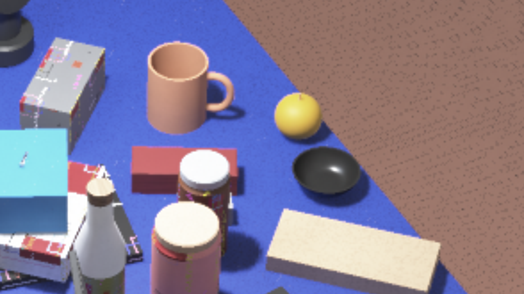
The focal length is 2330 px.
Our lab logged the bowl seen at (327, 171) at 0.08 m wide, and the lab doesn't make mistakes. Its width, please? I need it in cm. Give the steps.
Real size = 8.0 cm (your figure)
Answer: 8.0 cm
